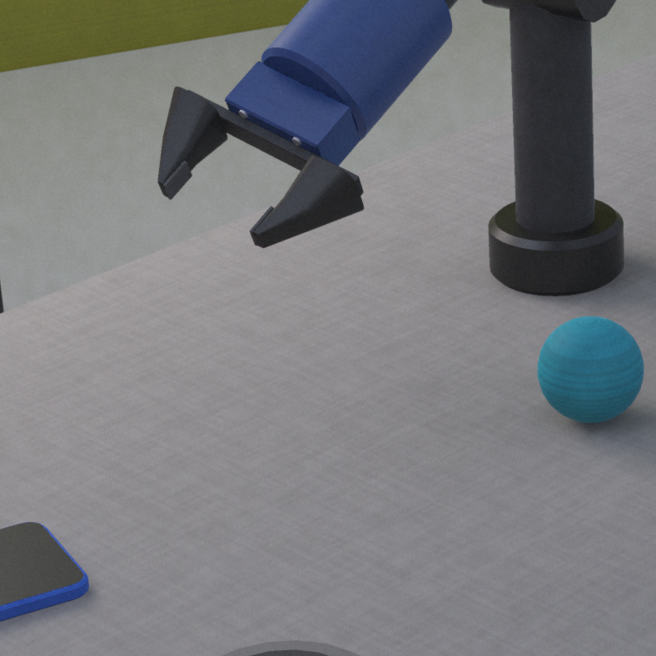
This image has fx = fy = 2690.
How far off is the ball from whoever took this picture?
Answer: about 1.4 m
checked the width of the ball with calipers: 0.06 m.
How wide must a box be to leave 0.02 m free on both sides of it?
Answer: 0.1 m
